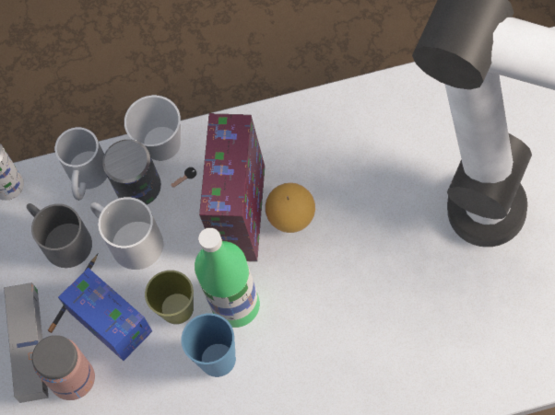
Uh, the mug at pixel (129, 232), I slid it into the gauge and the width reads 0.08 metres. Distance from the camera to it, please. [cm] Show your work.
True span ≈ 8.0 cm (your figure)
Edge pixels: (105, 242), (153, 218)
Span in the image = √((153 − 105)² + (242 − 218)²) = 54 px
Focal length ≈ 1600 px
Distance = focal length × true span ÷ span in the image = 1600 × 8.0 ÷ 54 = 237.0 cm
